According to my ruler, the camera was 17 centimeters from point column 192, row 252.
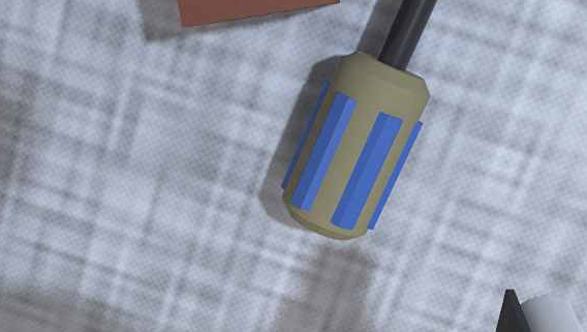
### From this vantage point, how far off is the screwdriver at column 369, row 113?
13.7 centimeters

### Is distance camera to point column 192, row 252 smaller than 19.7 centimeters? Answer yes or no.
Yes

